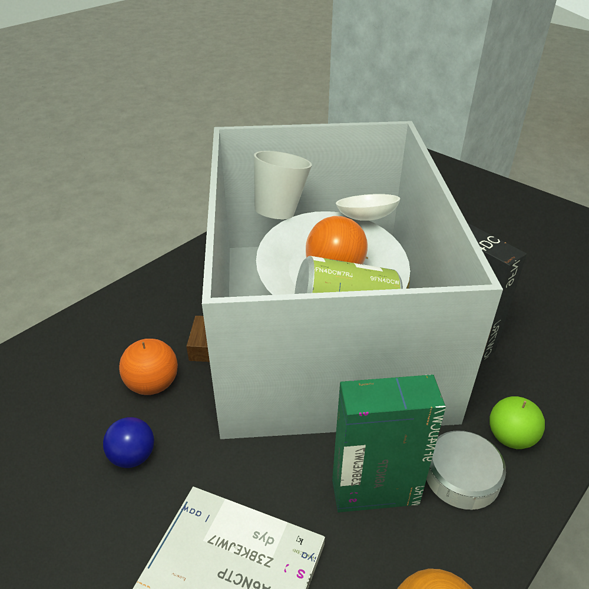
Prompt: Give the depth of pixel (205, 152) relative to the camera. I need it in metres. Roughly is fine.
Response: 2.85 meters

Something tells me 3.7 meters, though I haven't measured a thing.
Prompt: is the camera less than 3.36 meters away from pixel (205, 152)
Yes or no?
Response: Yes

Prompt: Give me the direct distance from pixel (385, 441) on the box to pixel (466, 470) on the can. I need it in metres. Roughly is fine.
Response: 0.14 meters

